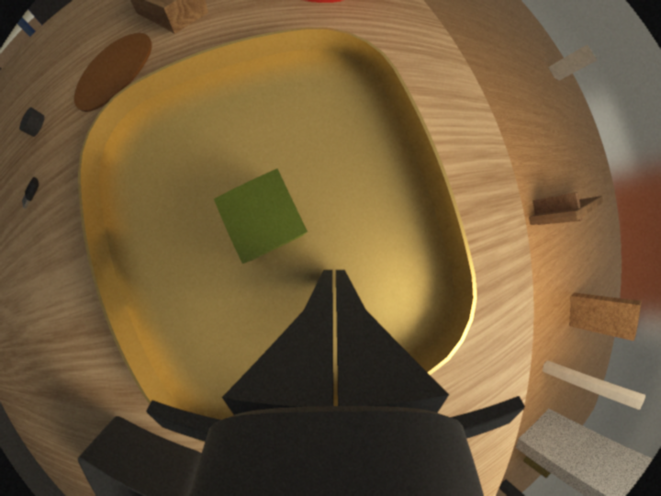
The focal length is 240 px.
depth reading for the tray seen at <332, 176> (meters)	0.148
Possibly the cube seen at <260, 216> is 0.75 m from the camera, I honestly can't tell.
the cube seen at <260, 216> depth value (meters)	0.107
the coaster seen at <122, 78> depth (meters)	0.113
